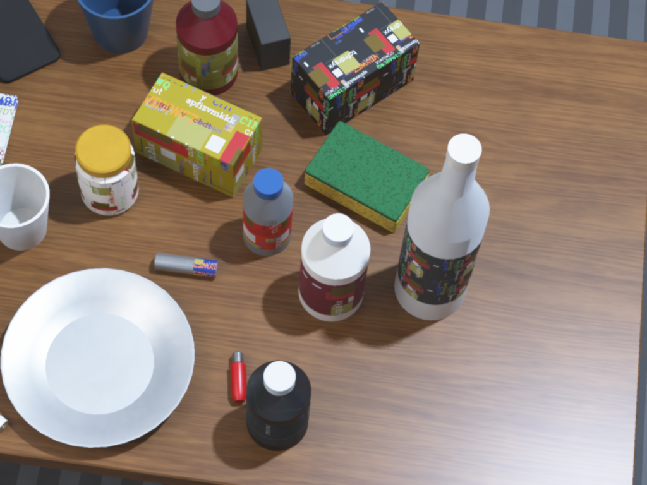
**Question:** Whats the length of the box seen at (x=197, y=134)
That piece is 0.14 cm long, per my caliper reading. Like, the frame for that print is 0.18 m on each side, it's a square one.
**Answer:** Roughly 0.14 m. The 0.14 cm figure must have the wrong number or unit.

